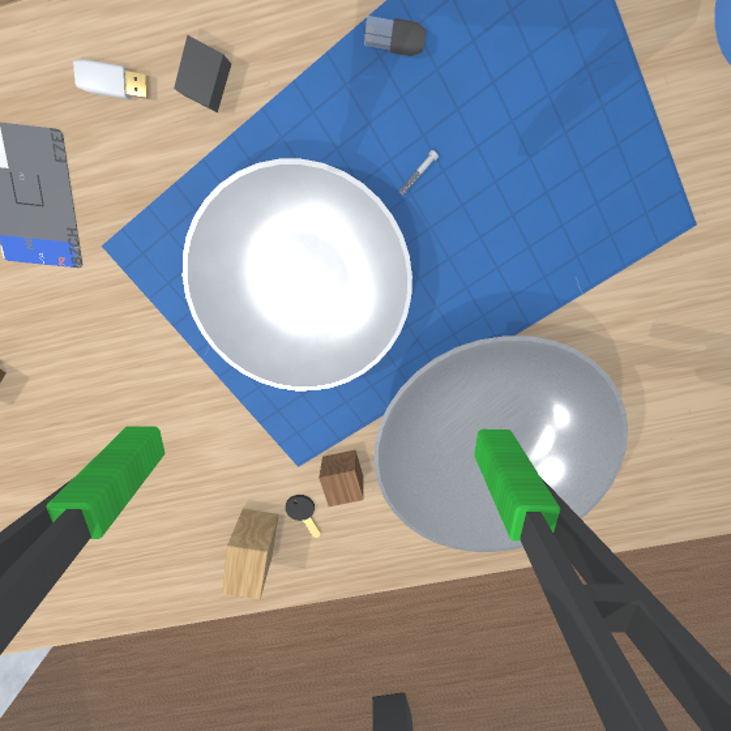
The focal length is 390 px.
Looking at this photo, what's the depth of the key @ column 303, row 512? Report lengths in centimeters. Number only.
34.8
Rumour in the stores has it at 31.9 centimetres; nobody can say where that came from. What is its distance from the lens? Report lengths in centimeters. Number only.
34.8
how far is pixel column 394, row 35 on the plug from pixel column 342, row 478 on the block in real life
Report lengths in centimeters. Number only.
28.7
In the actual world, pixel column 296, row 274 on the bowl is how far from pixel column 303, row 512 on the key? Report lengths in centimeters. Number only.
20.9
